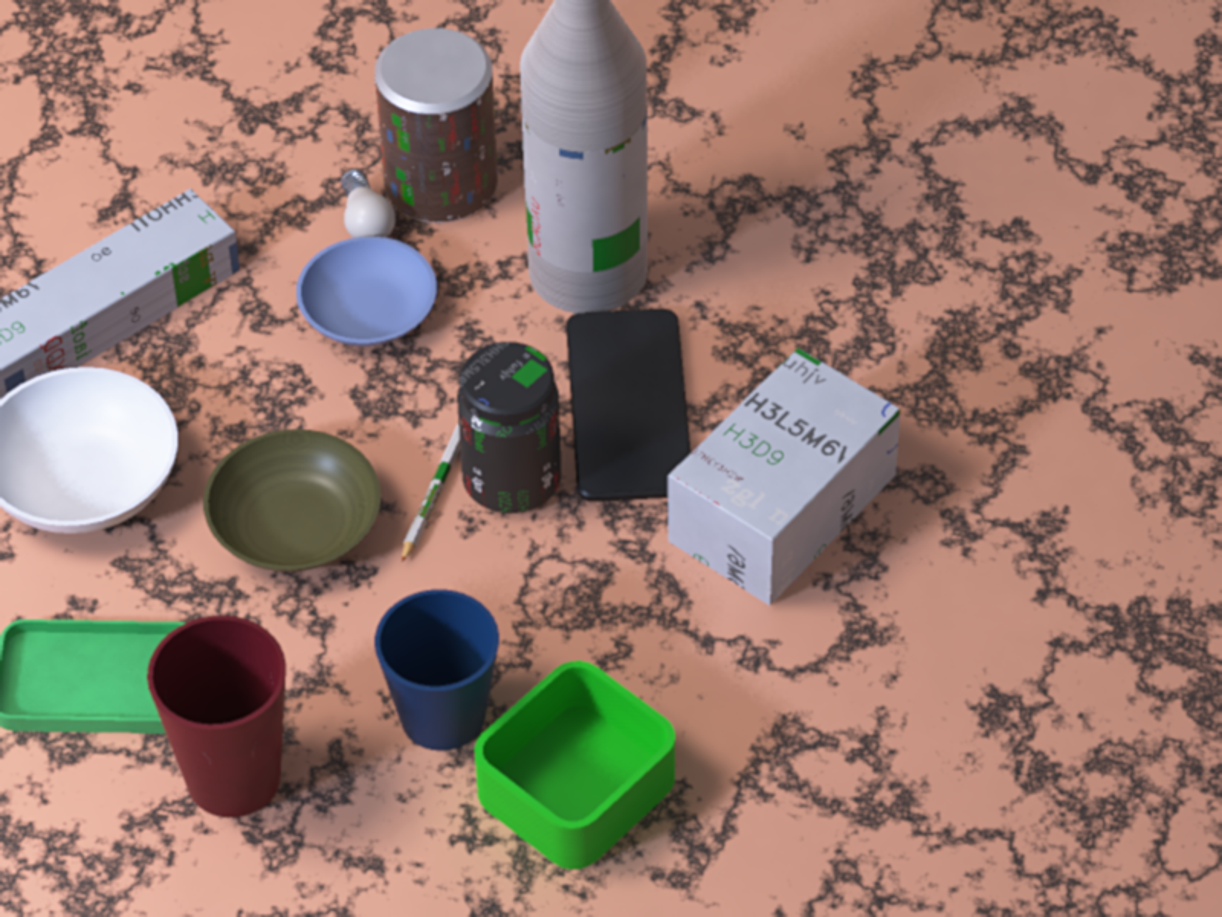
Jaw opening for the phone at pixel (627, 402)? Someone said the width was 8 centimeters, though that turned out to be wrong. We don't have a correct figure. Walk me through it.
Depth ≈ 232.6 cm
Endpoints: (571, 408), (685, 401)
Apparent size = √((685 − 571)² + (408 − 401)²) = 114 px
Focal length ≈ 3780 px
Actual size = depth × apparent size / focal length = 232.6 × 114 / 3780 = 7.0 cm
